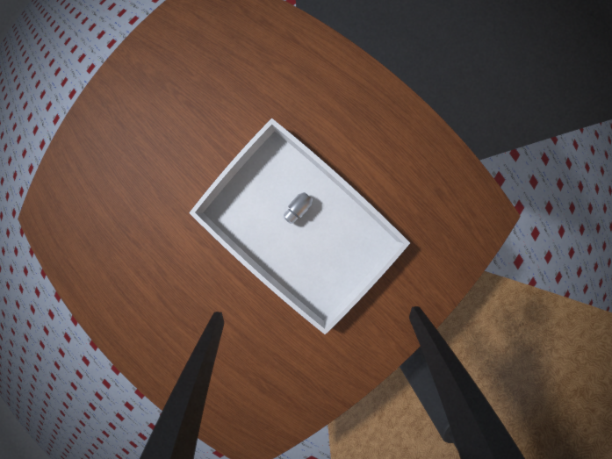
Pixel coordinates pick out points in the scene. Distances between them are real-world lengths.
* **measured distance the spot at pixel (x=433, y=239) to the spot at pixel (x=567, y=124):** 40.9 centimetres
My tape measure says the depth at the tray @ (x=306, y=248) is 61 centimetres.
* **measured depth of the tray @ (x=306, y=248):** 61 centimetres
